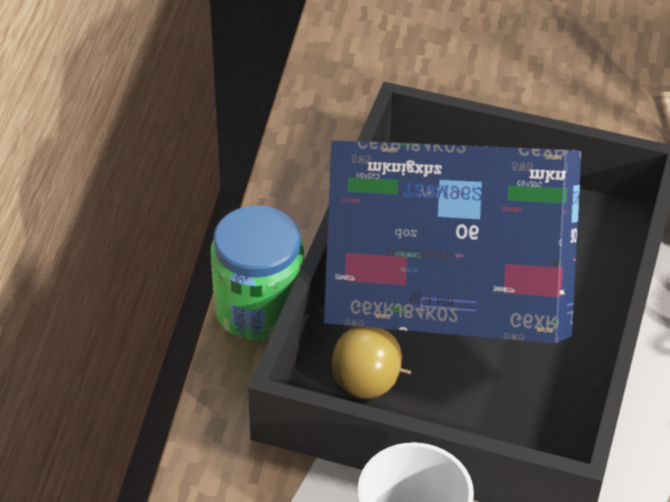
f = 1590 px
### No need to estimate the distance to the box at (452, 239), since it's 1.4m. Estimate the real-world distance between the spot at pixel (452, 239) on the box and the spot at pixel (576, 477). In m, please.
Approximately 0.23m

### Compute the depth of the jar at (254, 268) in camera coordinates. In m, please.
Approximately 1.44m

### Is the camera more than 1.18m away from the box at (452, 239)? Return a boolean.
True

